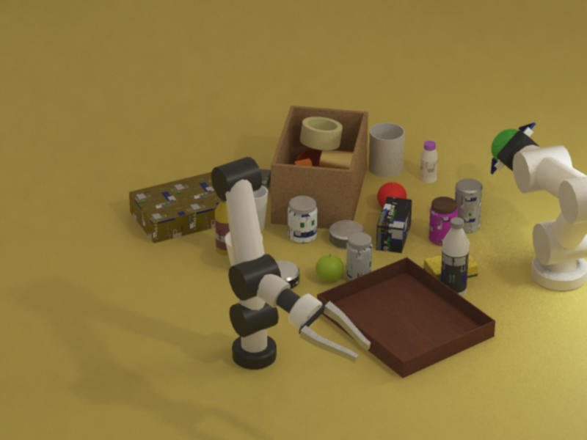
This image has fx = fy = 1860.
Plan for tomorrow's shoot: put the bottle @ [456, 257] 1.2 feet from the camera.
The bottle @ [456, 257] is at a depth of 14 feet.
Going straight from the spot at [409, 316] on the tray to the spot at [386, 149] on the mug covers 2 feet.
